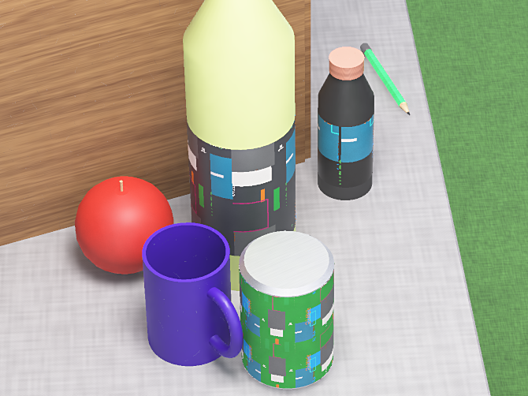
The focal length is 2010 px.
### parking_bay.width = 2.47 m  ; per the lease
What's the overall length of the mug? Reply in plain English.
0.12 m.

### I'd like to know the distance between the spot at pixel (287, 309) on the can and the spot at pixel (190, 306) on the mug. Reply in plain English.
That's roughly 0.09 m.

